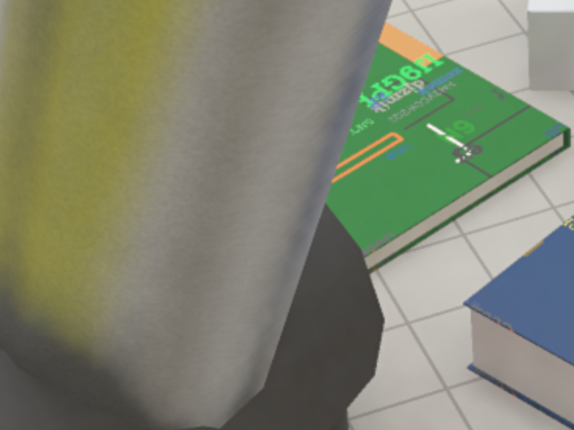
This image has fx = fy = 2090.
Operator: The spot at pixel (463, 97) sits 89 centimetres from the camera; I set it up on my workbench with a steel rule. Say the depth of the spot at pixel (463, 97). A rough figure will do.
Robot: 89 centimetres
